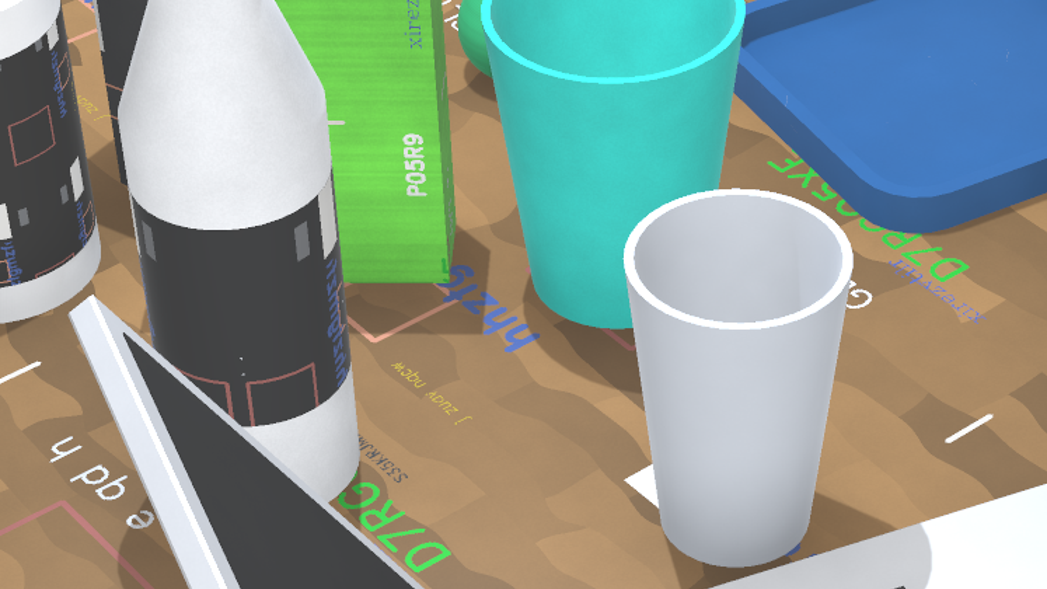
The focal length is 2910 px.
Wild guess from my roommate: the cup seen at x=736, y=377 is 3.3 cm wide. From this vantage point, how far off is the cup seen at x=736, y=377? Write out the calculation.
Actual span: about 5.8 cm
Endpoints: (638, 361), (831, 393)
Apparent span = sqrt((831 - 638)^2 + (393 - 361)^2) = 196 px
Depth = focal length * actual span / apparent span = 2910 * 5.8 / 196 = 86.1 cm
